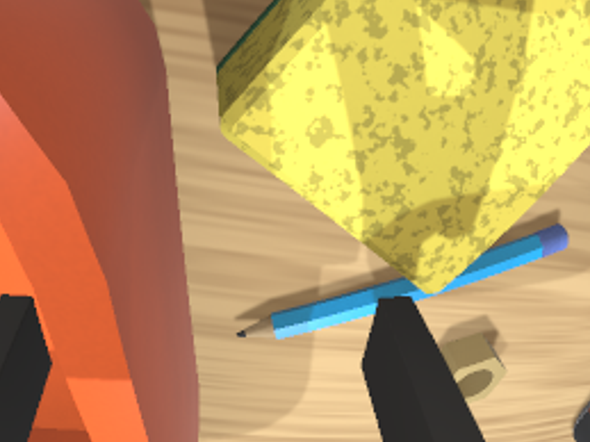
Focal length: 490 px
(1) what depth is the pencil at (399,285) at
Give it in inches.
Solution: 5.8 in.
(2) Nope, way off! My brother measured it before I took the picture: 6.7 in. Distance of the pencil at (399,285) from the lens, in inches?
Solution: 6.7 in.
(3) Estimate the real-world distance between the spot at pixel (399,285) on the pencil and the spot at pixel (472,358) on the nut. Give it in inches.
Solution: 2.2 in.
